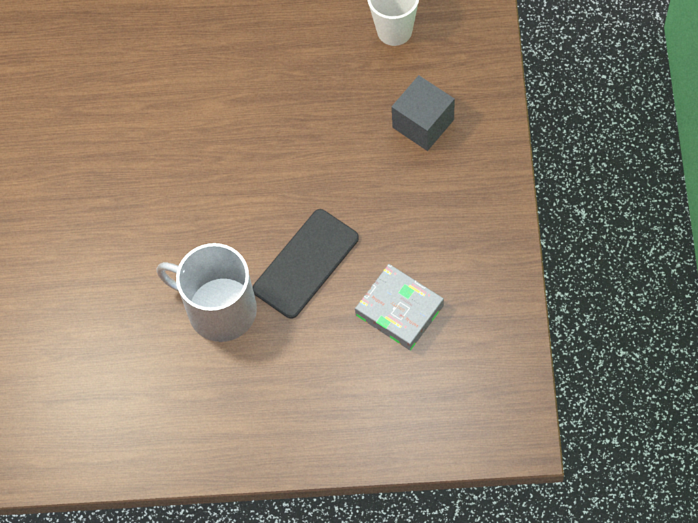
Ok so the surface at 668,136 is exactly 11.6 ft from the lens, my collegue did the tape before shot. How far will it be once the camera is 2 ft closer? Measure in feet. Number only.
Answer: 9.6
